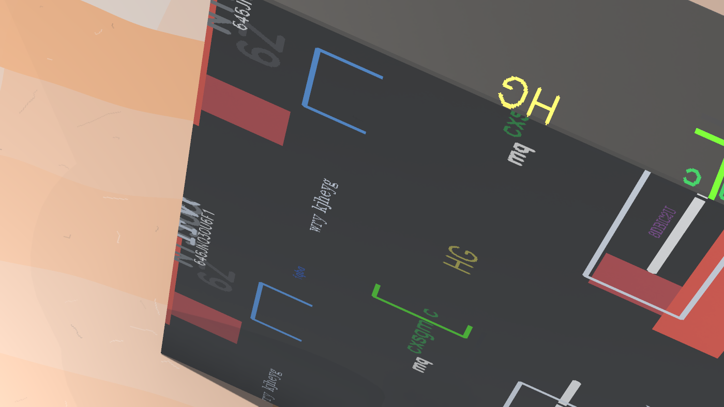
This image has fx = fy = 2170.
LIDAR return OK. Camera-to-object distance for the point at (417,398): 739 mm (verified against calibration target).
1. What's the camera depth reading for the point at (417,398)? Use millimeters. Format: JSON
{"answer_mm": 739}
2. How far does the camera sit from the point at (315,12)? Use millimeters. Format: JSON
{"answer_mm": 550}
